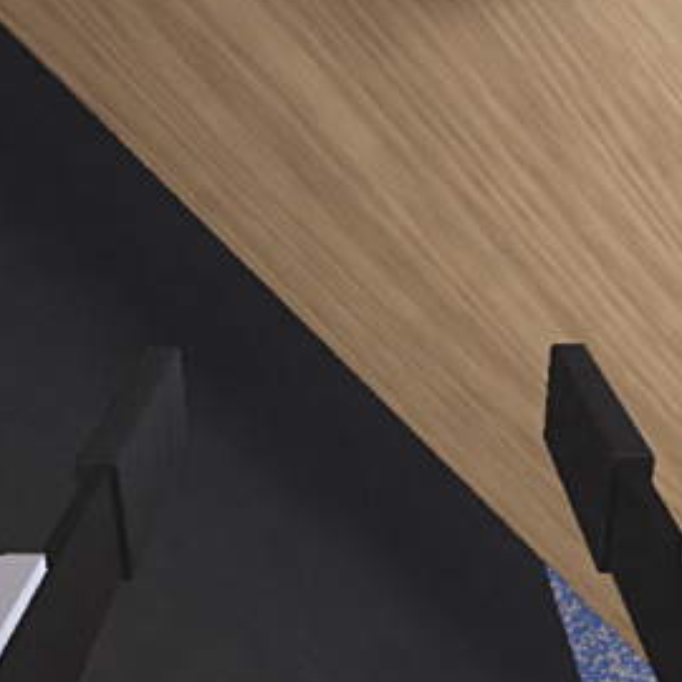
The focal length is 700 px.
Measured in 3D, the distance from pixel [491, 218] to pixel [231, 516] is 356 mm.
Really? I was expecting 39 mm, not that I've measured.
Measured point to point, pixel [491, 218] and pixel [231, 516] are 356 mm apart.
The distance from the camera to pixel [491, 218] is 508 mm.
